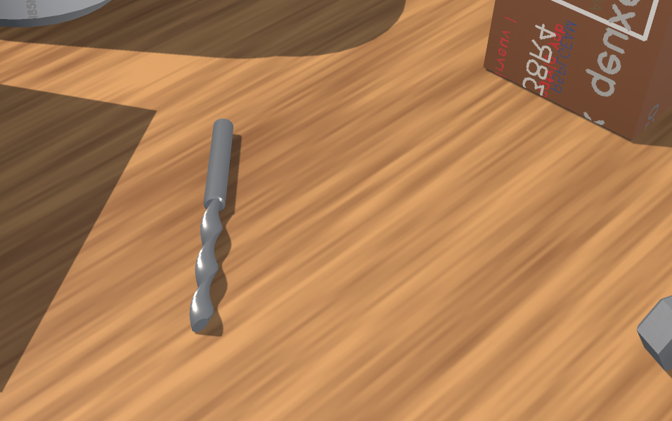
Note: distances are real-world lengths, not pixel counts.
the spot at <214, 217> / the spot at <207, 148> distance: 2.6 centimetres
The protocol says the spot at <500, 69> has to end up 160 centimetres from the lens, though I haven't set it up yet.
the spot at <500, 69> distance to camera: 25.4 centimetres
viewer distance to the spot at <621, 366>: 19.1 centimetres
